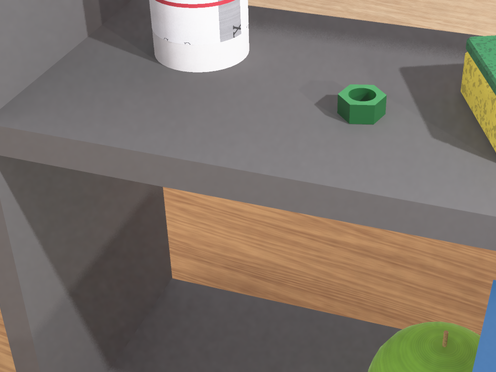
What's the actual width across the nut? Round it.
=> 2 cm
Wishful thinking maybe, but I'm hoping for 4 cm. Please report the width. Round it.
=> 2 cm
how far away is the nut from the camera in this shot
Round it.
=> 40 cm
